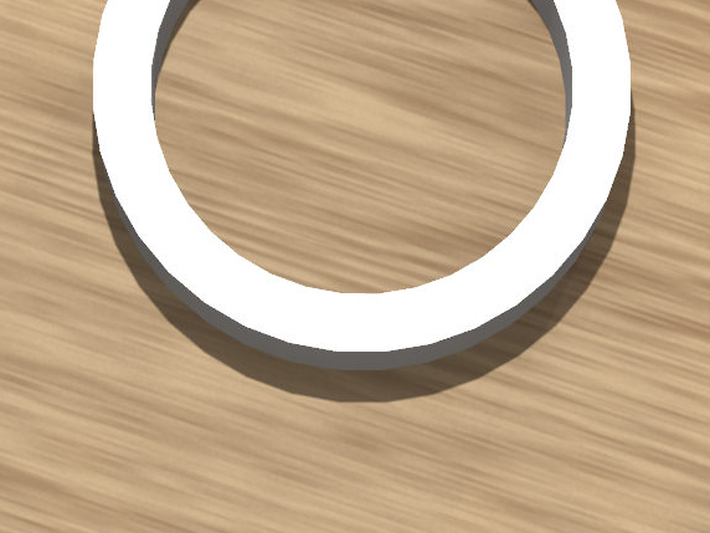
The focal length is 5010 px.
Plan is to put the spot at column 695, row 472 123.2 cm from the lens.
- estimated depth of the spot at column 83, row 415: 91.4 cm
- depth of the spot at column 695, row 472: 91.4 cm
